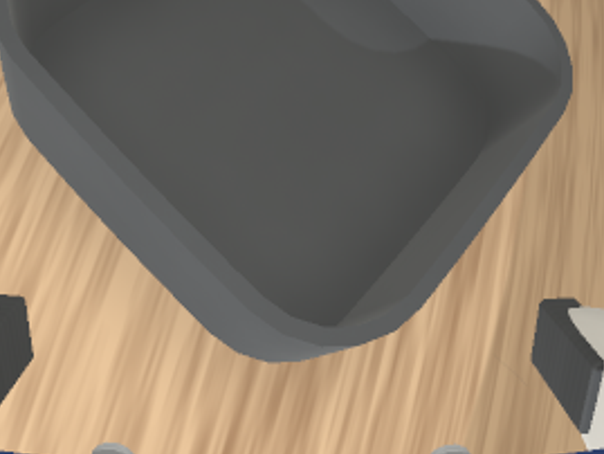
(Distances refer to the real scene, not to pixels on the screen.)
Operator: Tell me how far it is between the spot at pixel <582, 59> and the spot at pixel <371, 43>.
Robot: 154 millimeters
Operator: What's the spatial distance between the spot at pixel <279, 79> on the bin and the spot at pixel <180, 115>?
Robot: 53 millimeters
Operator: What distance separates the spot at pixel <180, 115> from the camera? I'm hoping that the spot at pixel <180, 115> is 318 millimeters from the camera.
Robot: 295 millimeters
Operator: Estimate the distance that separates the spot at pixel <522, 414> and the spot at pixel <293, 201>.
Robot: 155 millimeters
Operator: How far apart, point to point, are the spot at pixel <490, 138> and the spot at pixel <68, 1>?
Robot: 224 millimeters
